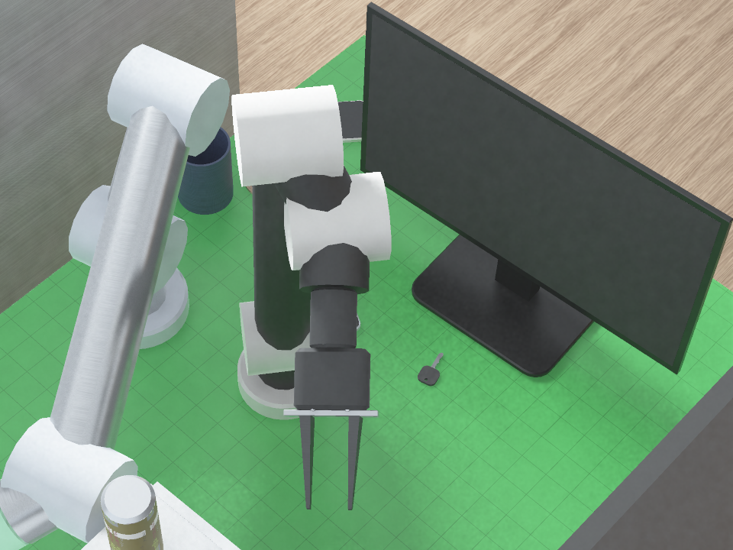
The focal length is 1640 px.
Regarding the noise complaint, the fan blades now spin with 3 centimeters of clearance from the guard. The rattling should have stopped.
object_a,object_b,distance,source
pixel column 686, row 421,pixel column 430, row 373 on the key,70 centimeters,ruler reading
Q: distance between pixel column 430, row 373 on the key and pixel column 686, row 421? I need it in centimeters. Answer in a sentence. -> The segment joining pixel column 430, row 373 on the key and pixel column 686, row 421 has a length of 70 centimeters.
